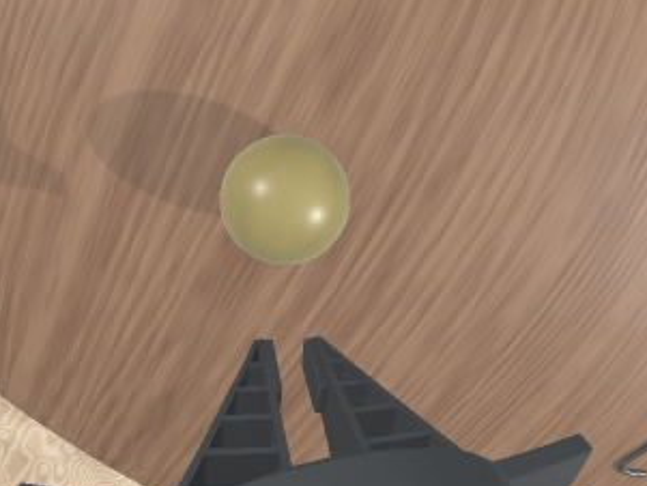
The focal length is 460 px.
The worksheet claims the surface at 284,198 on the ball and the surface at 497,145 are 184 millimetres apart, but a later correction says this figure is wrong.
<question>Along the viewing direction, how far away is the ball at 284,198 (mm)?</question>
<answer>130 millimetres</answer>
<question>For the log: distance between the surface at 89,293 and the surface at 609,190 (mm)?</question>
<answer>234 millimetres</answer>
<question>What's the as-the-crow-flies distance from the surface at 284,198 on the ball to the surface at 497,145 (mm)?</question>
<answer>87 millimetres</answer>
